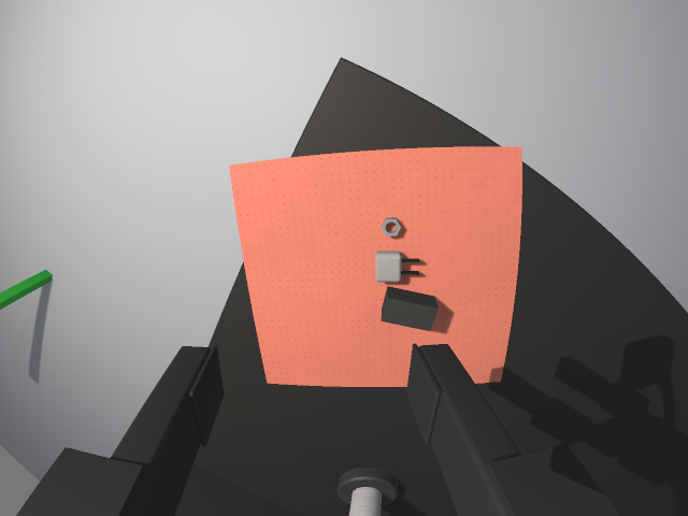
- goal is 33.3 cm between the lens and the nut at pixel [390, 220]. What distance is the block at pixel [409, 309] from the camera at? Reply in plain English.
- The camera sees the block at pixel [409, 309] at a depth of 33.2 cm.
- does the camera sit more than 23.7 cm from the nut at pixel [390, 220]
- yes
